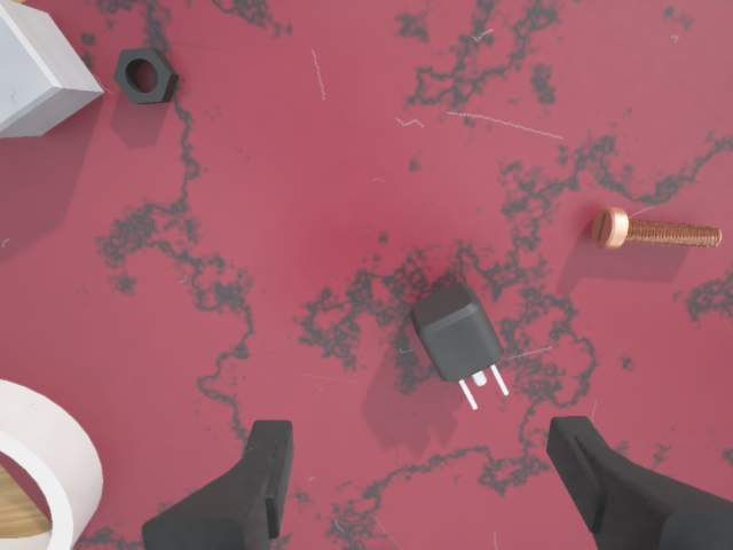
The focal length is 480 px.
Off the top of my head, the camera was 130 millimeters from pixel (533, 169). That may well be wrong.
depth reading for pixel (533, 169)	176 millimeters
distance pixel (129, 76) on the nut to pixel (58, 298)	89 millimeters
